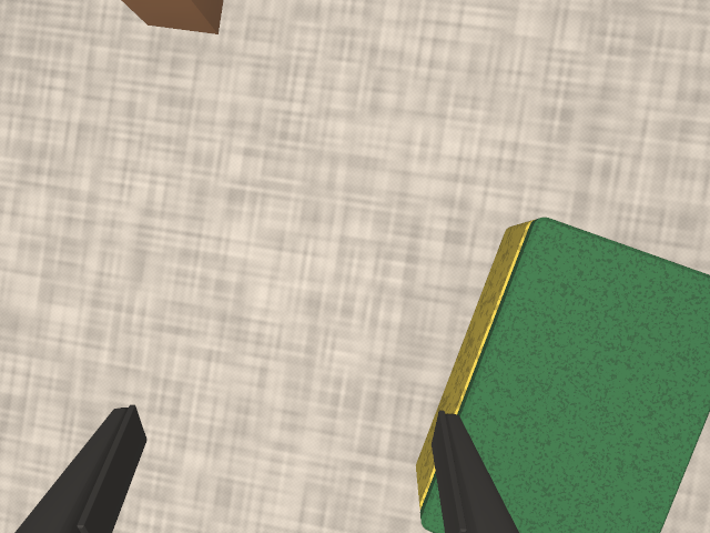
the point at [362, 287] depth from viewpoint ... 0.164 meters
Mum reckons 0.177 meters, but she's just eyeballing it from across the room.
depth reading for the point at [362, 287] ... 0.164 meters
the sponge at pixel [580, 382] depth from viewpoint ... 0.123 meters
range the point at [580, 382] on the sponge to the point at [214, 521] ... 0.128 meters
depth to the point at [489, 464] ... 0.125 meters
